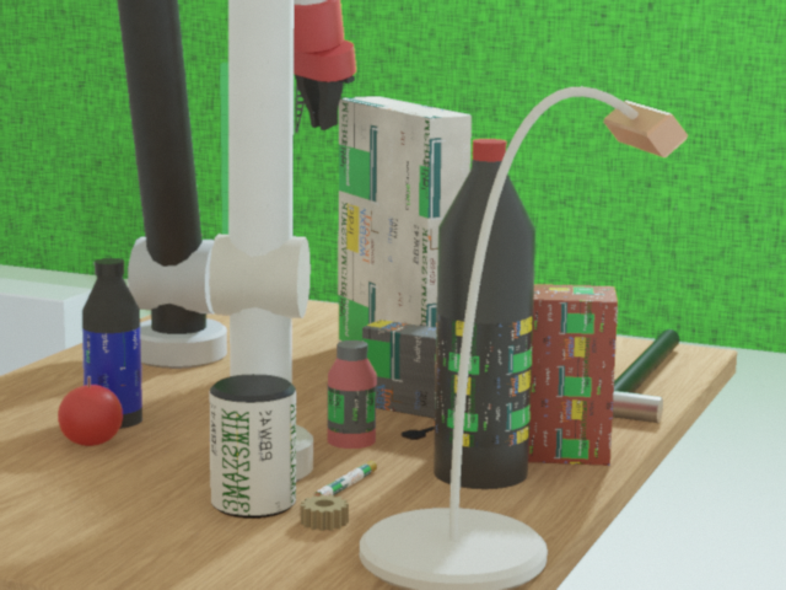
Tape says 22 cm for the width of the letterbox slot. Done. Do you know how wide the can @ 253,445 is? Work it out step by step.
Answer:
Distance ≈ 136.9 cm
Edges: (210, 446), (295, 446)
Size in pixels = 295 - 210 = 85 px
Focal length ≈ 1600 px
True size = distance · size in pixels / focal length = 136.9 · 85 / 1600 = 7.3 cm
